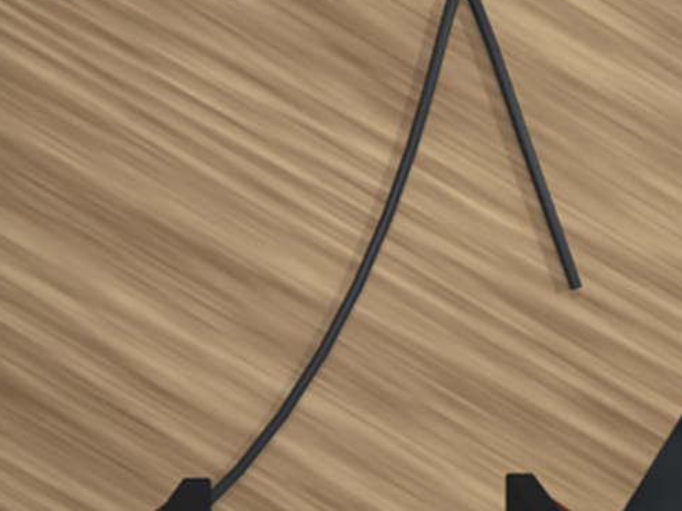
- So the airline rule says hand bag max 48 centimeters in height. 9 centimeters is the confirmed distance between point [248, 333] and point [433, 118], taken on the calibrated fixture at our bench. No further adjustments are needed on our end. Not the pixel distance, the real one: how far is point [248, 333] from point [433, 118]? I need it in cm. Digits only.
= 9
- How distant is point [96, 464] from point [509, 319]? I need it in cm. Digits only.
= 14.1
